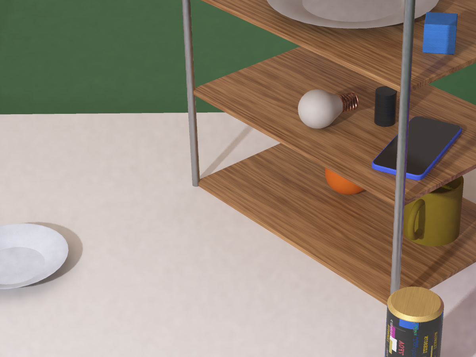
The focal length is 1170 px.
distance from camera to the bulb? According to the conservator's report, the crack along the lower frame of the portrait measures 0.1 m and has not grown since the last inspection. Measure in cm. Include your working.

Physical size ~ 4.5 cm
Edge pixels: (328, 92), (328, 125)
Apparent size = 125 - 92 = 33 px
Distance from the camera = focal length * physical size / apparent size = 1170 * 4.5 / 33 = 159.5 cm
